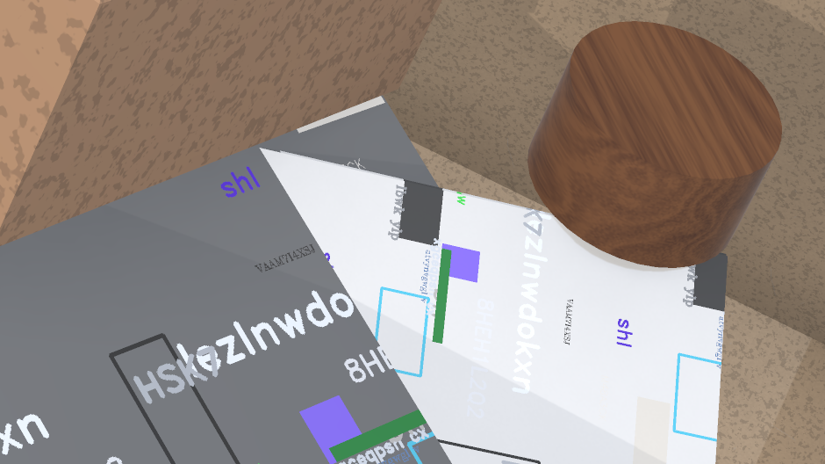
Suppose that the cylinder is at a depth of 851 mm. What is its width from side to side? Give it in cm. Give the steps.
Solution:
Distance ~ 85.1 cm, as given
Edges: (553, 94), (753, 194)
Apparent span = sqrt((753 - 553)**2 + (194 - 94)**2) = 224 px
Focal length ~ 3650 px
True span = distance * apparent span / focal length = 85.1 * 224 / 3650 = 5.2 cm
